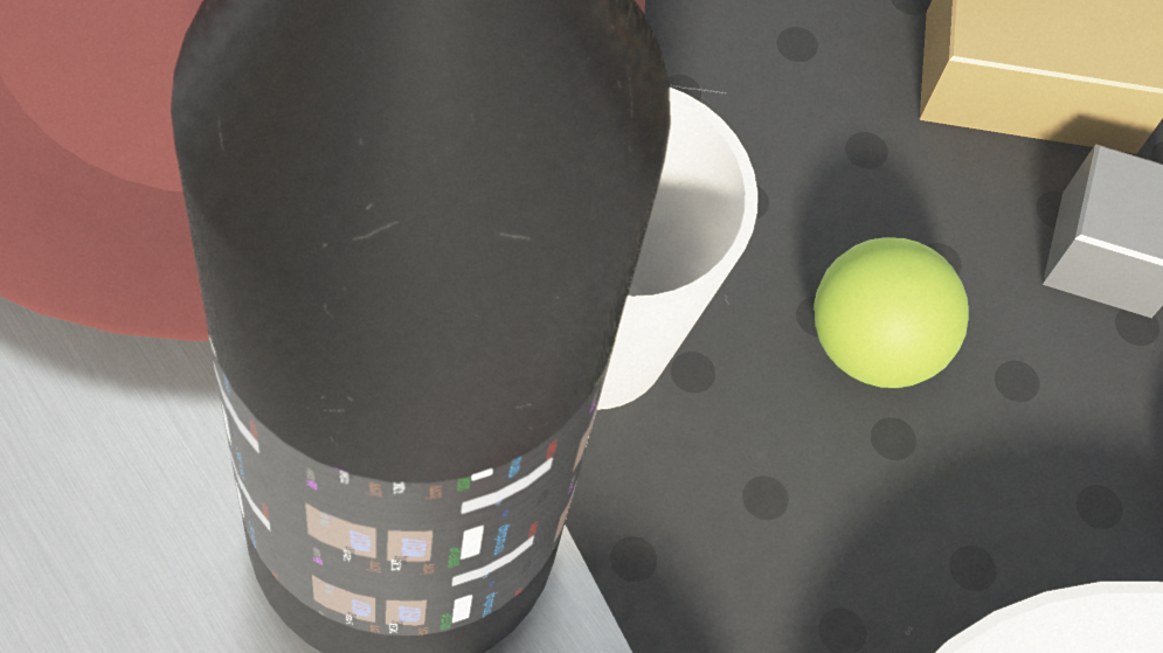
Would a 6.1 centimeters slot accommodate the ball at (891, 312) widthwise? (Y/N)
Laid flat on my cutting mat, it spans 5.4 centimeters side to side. Y
